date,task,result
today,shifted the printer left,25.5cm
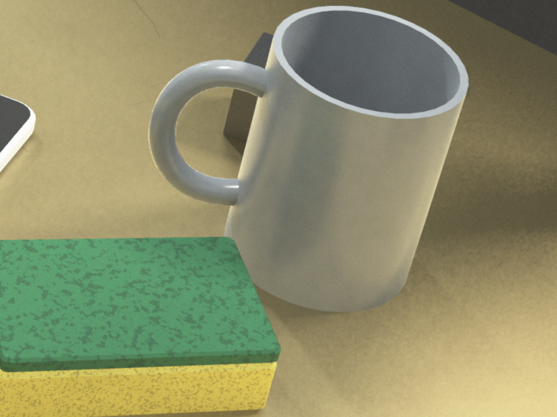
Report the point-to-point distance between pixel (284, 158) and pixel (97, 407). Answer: 11.4cm
